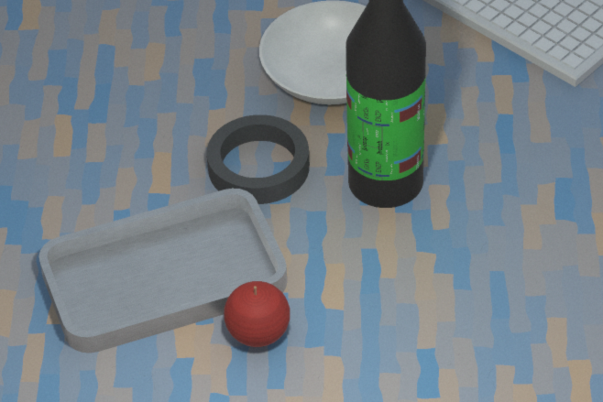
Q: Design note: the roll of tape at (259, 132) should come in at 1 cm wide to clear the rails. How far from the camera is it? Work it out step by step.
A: Real size ≈ 10.3 cm
Endpoints: (207, 159), (309, 159)
Size in pixels = 309 - 207 = 102 px
Focal length ≈ 2050 px
Distance from the camera = focal length · real size / size in pixels = 2050 · 10.3 / 102 = 207.0 cm
